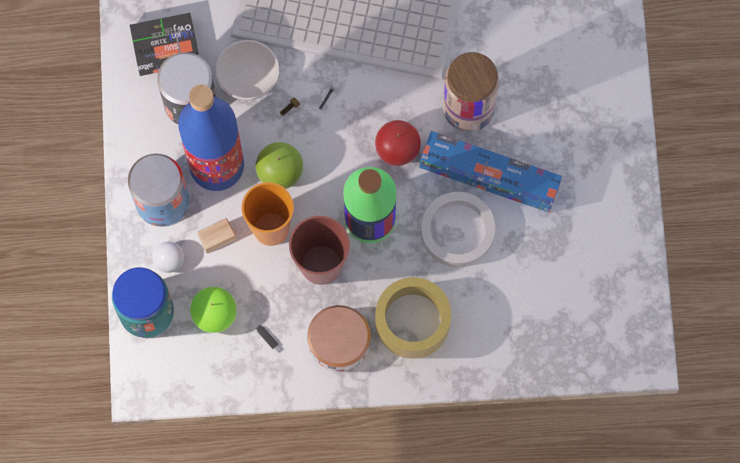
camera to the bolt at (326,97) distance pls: About 3.27 metres
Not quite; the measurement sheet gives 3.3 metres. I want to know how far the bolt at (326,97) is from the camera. 3.3 metres
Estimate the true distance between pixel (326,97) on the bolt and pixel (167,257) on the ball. About 0.32 metres
